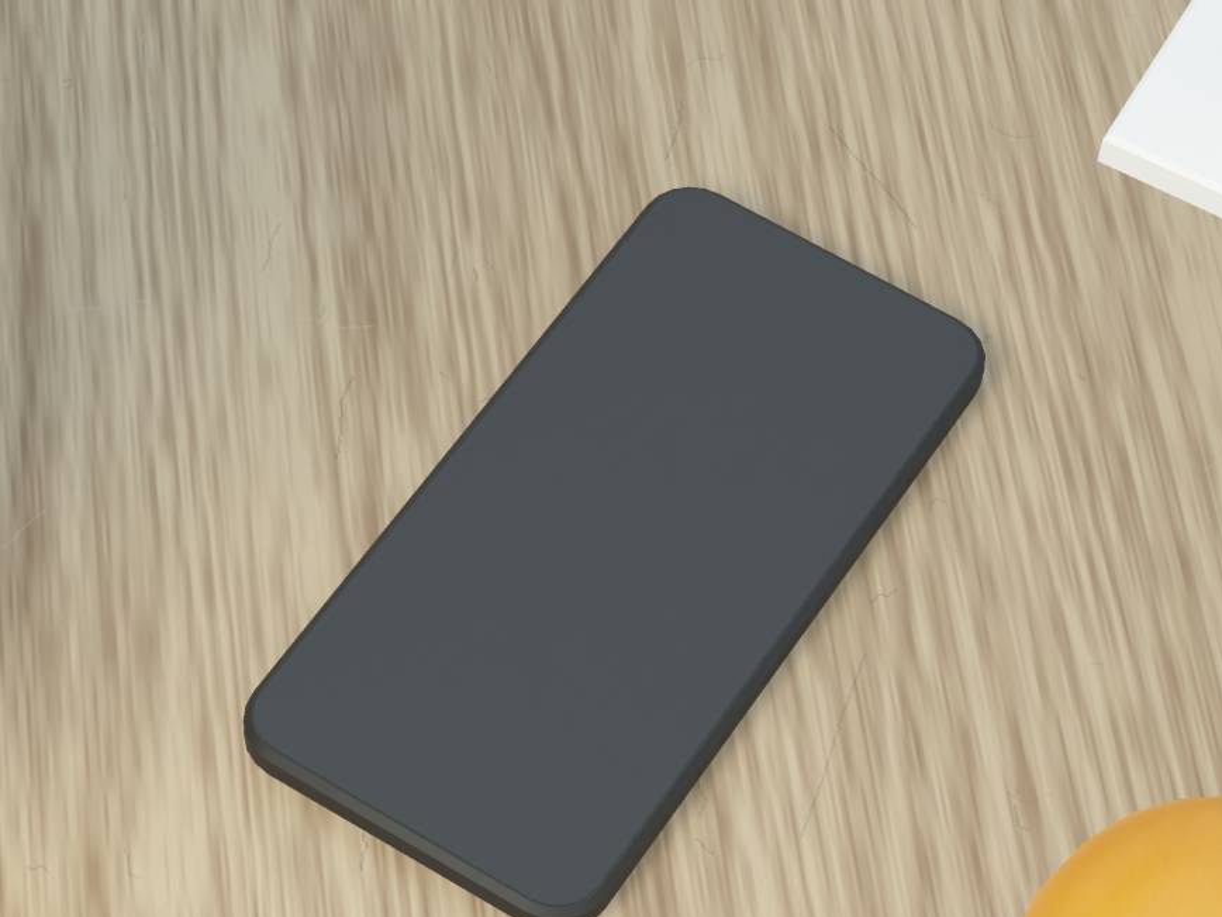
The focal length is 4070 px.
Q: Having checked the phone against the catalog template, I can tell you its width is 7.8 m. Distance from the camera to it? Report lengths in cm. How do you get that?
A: 7.8 m can't be right, so I'll go by the picture.
True size ≈ 7.8 cm
Endpoints: (461, 437), (778, 666)
Apparent size = √((778 − 461)² + (666 − 437)²) = 391 px
Depth = focal length × true size / apparent size = 4070 × 7.8 / 391 = 81.2 cm
